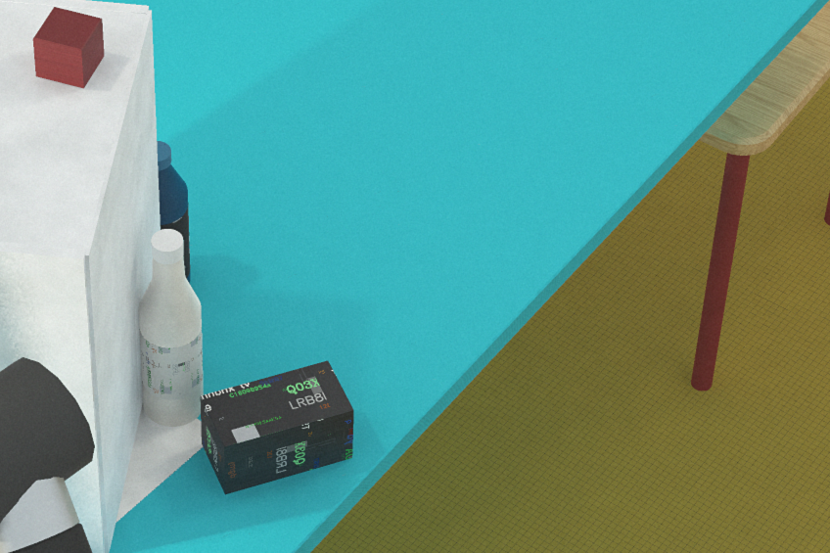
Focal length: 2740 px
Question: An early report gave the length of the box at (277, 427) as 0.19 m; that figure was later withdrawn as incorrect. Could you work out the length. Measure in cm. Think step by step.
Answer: Distance ≈ 263.2 cm
Edge pixels: (204, 447), (350, 405)
Apparent size = √((350 − 204)² + (447 − 405)²) = 152 px
Actual size = distance × apparent size ÷ focal length = 263.2 × 152 ÷ 2740 = 14.6 cm
